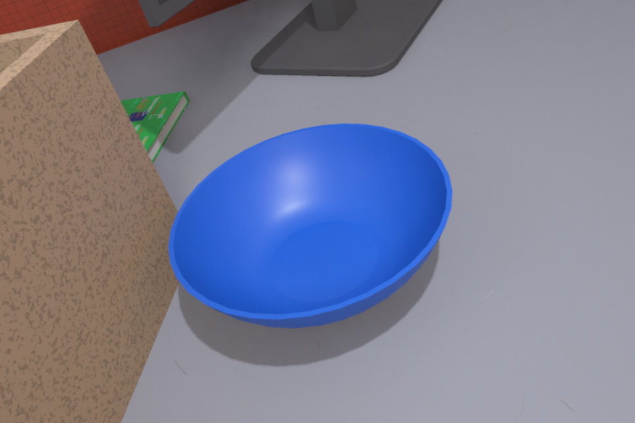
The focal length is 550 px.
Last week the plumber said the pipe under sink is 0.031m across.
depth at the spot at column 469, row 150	0.409m
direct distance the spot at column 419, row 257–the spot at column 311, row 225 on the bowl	0.122m
